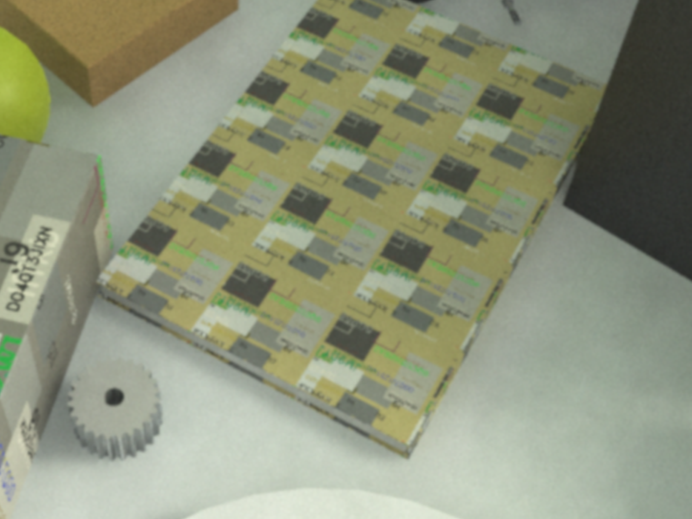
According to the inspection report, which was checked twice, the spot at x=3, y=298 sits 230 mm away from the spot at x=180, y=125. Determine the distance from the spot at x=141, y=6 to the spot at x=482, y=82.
232 mm

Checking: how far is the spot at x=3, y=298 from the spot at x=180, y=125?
230 mm

